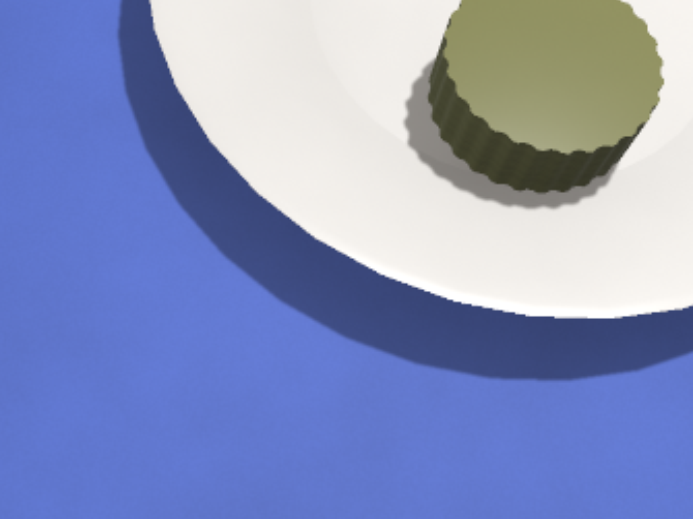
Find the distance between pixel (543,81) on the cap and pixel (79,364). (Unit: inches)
4.6
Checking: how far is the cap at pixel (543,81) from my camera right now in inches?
9.1
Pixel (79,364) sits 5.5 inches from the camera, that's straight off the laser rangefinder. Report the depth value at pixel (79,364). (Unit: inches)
5.5
